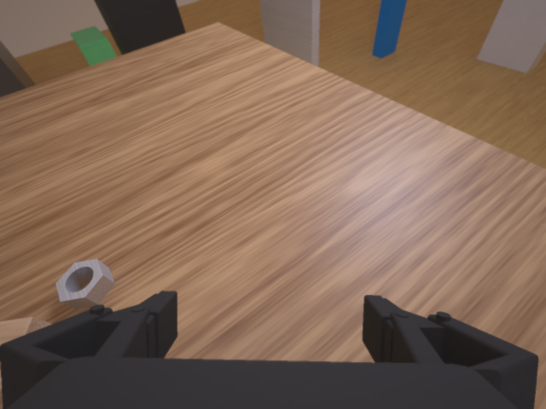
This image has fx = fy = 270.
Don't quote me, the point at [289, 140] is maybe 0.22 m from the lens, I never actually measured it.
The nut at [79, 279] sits 0.18 m from the camera.
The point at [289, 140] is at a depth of 0.25 m.
